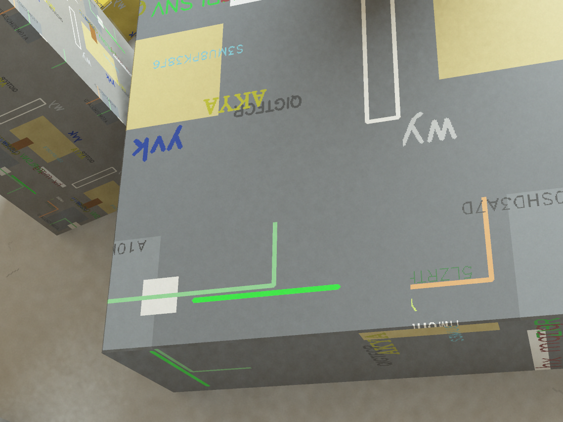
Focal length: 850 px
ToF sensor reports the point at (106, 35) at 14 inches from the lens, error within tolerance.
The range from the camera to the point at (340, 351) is 11.1 inches.
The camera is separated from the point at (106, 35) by 14 inches.
